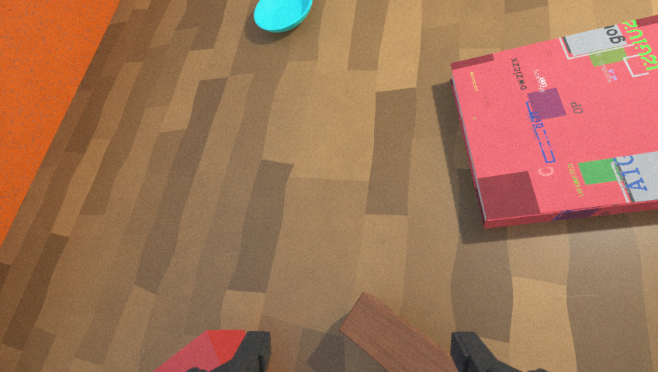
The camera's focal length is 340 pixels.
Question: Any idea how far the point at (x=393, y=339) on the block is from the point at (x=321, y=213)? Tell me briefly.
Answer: approx 136 mm

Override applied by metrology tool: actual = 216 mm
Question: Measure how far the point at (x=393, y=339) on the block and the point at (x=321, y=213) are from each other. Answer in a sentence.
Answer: The answer is 216 mm.

